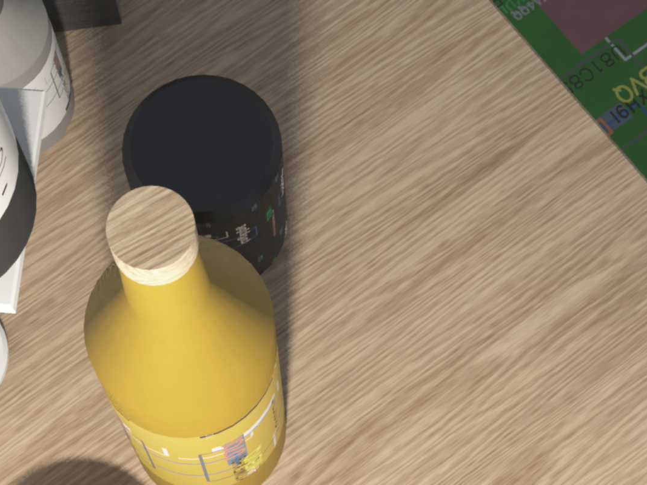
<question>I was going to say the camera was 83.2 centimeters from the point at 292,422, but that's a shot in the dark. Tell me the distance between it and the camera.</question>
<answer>86.9 centimeters.</answer>
